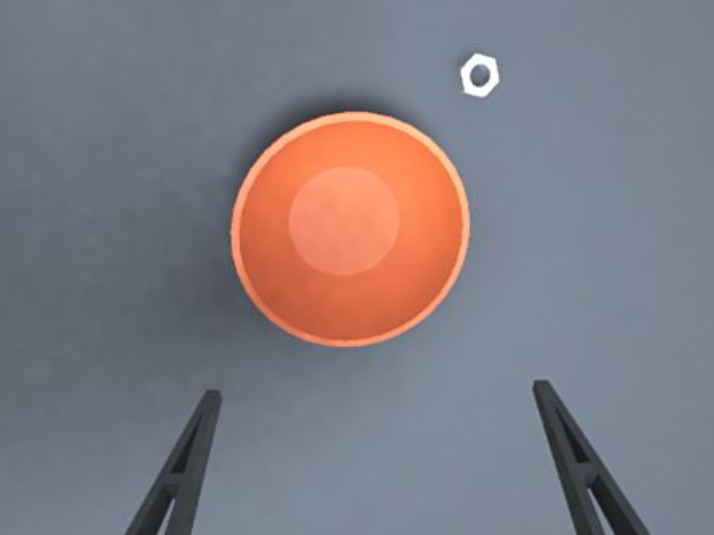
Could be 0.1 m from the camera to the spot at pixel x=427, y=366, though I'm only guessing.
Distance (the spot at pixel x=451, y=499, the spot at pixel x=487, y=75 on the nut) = 0.25 m
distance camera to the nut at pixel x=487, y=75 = 0.22 m
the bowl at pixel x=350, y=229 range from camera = 0.24 m
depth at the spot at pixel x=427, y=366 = 0.27 m
